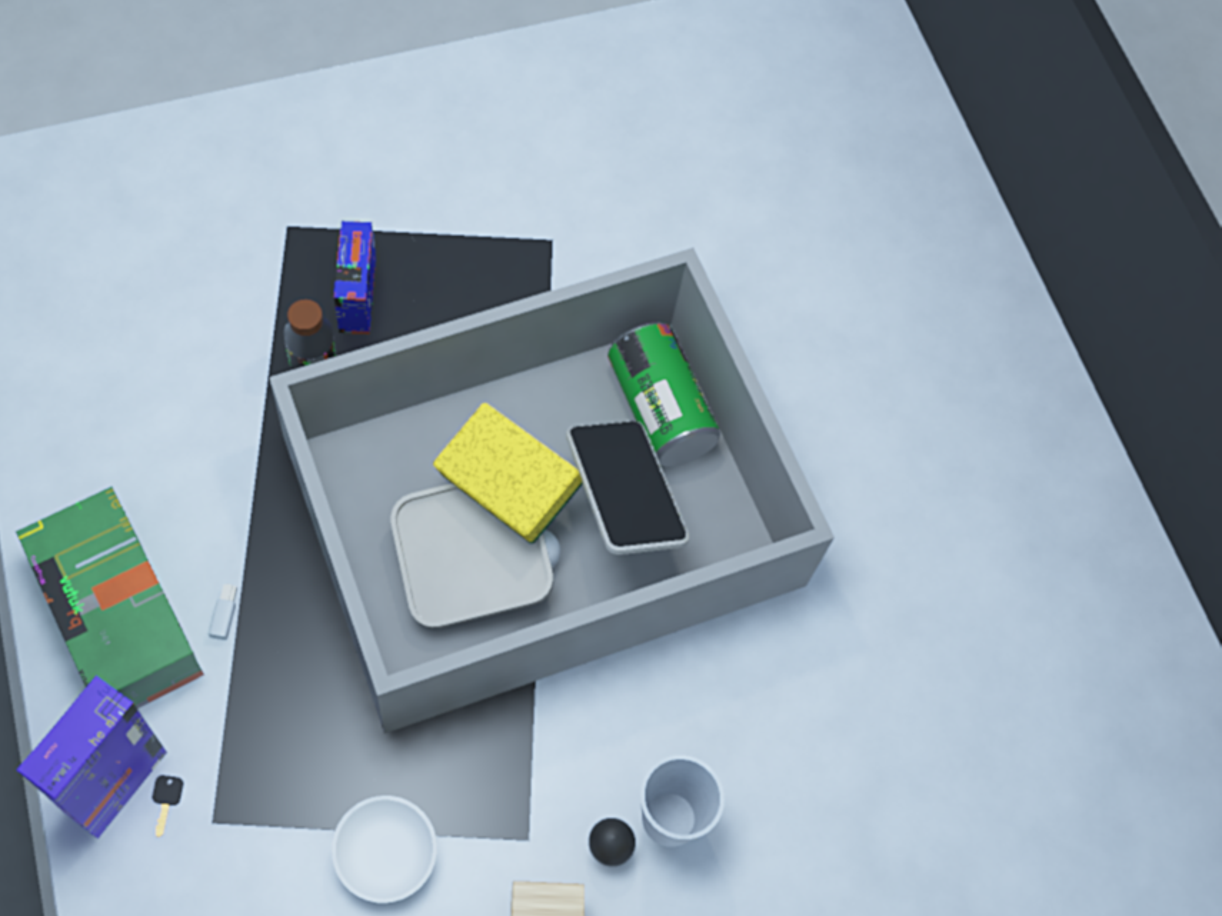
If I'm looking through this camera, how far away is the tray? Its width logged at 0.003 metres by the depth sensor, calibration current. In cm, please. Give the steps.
0.003 metres can't be right, so I'll go by the picture.
Real span ≈ 10.9 cm
Edges: (401, 566), (520, 537)
Span in pixels = sqrt((520 - 401)^2 + (566 - 537)^2) = 122 px
Focal length ≈ 1570 px
Distance = focal length * real span / span in pixels = 1570 * 10.9 / 122 = 140.3 cm
